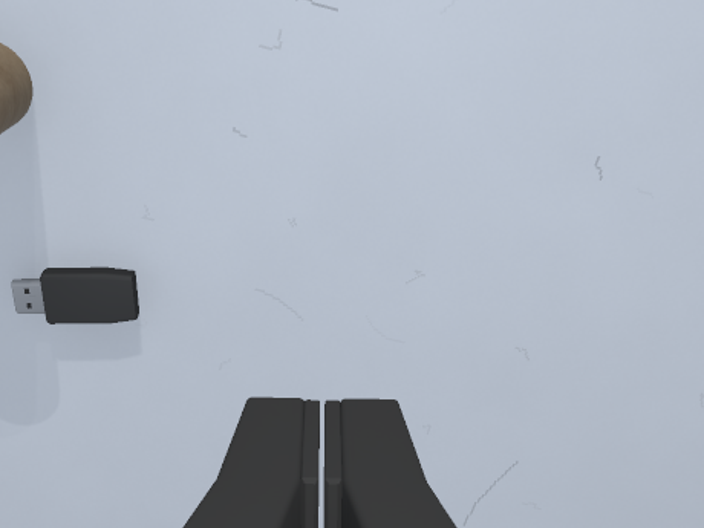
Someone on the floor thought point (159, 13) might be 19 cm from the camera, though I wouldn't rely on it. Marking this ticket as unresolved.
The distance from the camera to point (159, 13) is 16 cm.
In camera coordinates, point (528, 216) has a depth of 18 cm.
